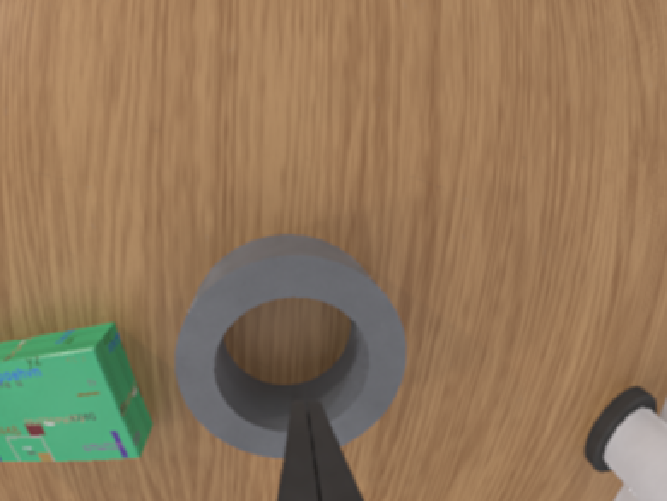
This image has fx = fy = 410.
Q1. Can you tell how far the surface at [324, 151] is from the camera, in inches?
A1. ~8.5 inches.

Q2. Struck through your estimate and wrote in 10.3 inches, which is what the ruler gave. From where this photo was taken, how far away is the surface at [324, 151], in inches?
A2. 10.3 inches.

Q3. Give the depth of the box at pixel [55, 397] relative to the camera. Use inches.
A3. ~8.8 inches.

